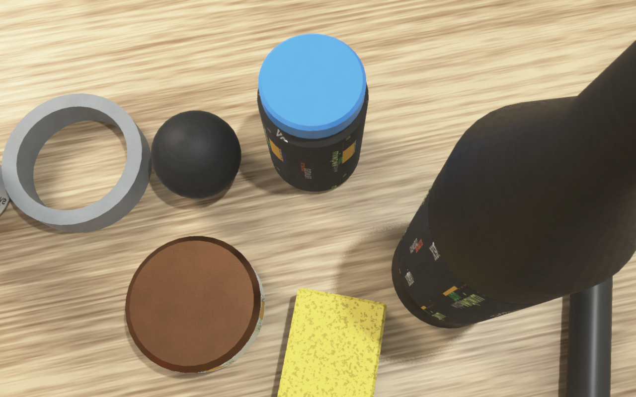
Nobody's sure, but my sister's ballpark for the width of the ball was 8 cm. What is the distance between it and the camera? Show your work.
Physical size ≈ 5.7 cm
Endpoints: (156, 174), (235, 134)
Size in the image = √((235 - 156)² + (174 - 134)²) = 89 px
Focal length ≈ 580 px
Depth = focal length · physical size / size in the image = 580 · 5.7 / 89 = 37.1 cm
